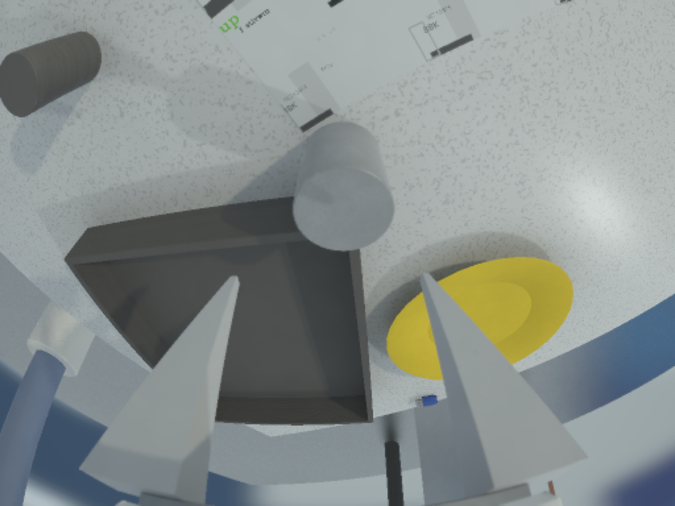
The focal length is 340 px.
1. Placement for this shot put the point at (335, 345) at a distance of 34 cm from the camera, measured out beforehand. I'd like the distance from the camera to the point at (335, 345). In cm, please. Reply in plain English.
It's 34 cm away.
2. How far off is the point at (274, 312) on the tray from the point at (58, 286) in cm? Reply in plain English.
I get 26.4 cm.
